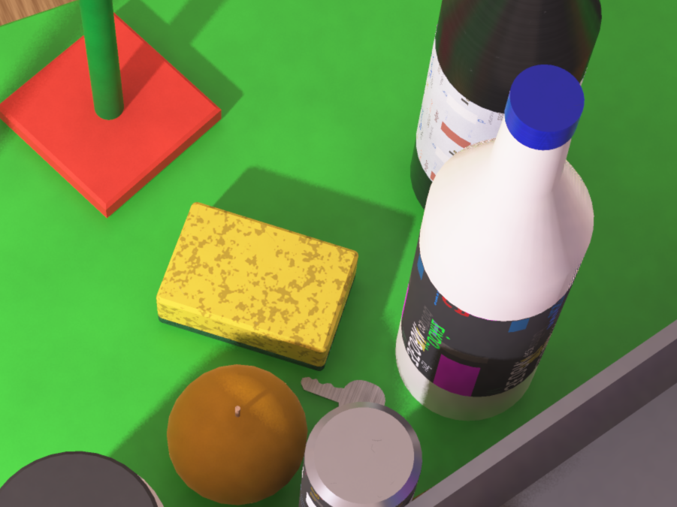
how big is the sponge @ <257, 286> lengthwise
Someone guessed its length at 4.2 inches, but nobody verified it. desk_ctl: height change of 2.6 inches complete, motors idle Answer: 3.7 inches
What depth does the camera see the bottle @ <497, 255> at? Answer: 34 inches
